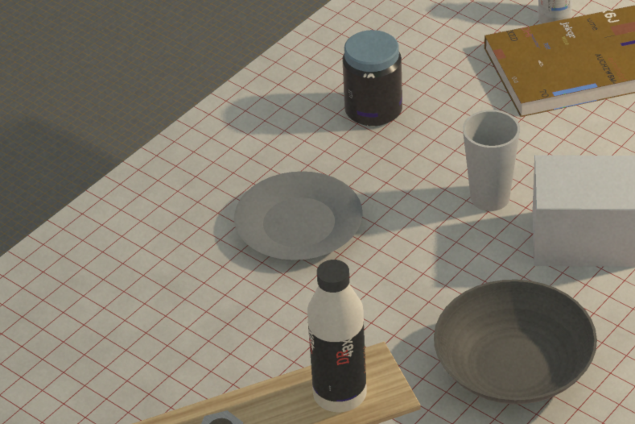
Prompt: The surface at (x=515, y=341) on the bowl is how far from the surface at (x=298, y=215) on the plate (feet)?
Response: Straight line: 1 ft.

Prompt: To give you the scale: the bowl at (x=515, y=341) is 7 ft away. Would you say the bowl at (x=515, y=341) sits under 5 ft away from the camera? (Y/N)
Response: N

